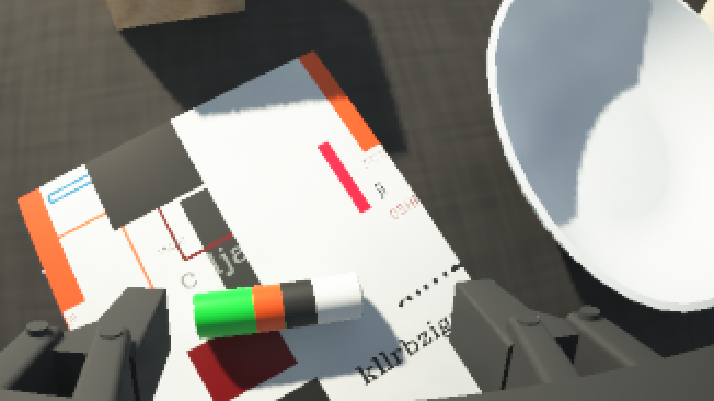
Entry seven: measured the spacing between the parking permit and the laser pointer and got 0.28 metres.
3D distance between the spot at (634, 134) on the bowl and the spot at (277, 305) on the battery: 0.178 metres
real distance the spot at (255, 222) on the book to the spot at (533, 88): 0.13 metres
